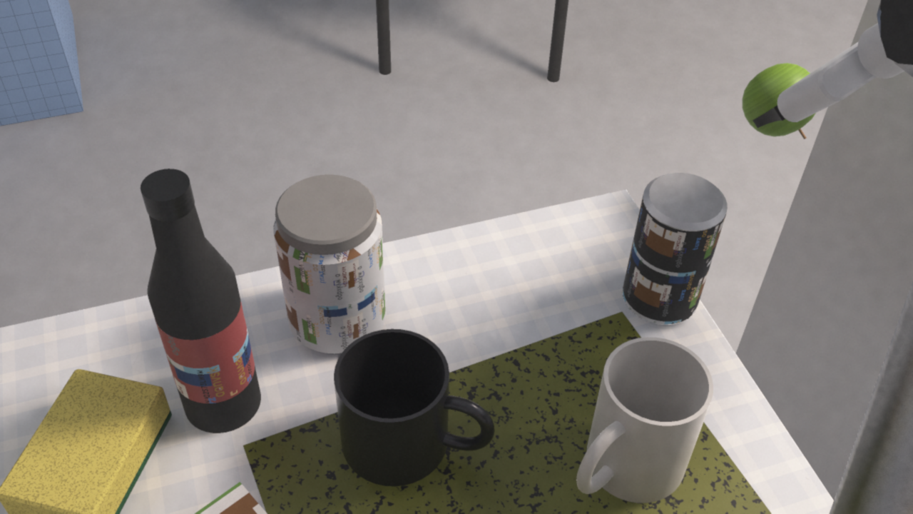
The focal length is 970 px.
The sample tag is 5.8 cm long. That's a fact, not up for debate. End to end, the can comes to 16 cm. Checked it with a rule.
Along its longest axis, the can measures 16 cm.
